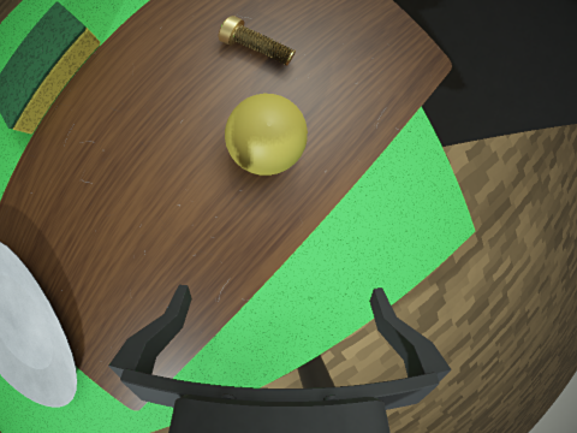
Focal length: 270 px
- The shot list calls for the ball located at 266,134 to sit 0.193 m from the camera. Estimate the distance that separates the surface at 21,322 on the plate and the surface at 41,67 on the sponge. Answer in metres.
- About 0.271 m.
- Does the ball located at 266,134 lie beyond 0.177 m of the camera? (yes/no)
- No.
